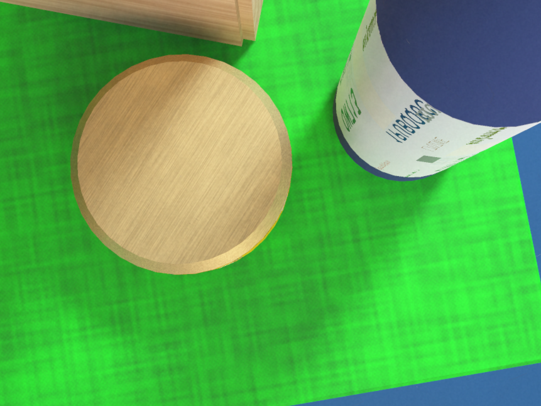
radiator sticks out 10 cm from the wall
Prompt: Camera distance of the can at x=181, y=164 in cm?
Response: 23

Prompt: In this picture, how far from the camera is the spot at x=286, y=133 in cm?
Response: 23.4

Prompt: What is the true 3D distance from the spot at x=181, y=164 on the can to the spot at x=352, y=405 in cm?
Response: 82.7

